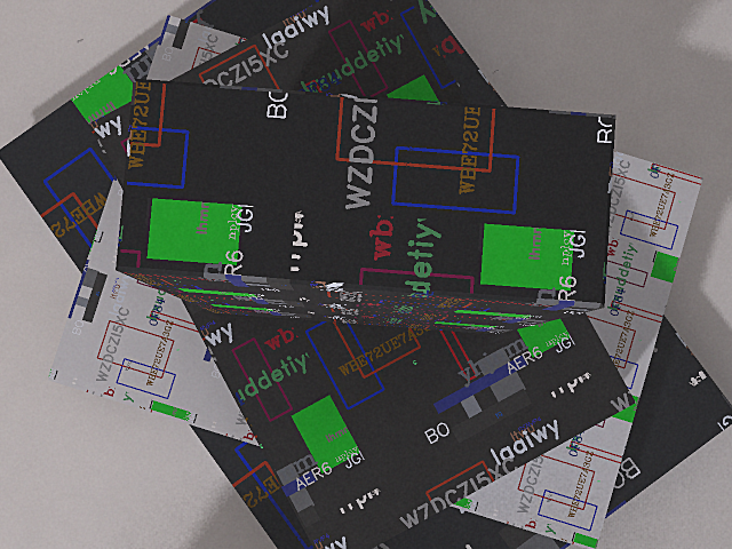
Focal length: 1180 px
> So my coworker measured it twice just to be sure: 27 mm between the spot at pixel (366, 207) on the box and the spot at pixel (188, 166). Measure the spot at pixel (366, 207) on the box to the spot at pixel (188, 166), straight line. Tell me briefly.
That's given as 27 mm.
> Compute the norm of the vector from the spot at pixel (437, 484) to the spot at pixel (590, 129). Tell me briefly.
It comes to 143 mm.
